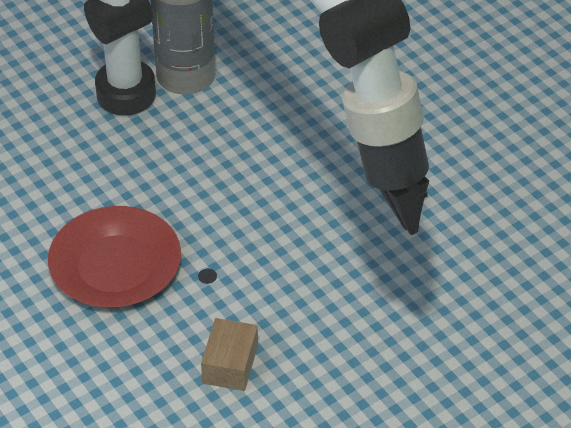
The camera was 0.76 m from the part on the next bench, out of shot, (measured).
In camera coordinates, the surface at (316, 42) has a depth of 2.24 m.
